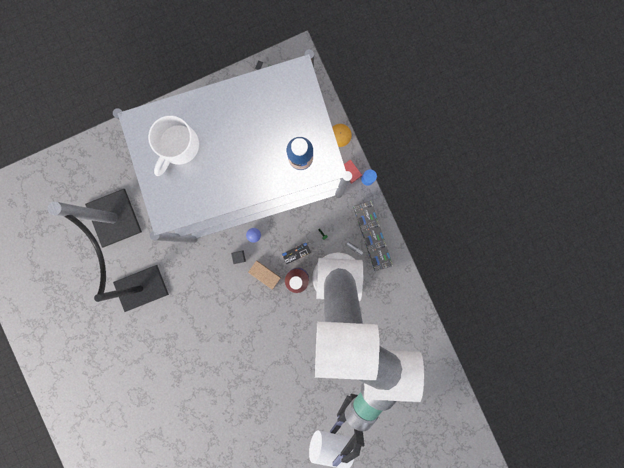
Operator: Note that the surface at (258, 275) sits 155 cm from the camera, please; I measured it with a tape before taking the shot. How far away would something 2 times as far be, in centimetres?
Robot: That comes to 310 cm.
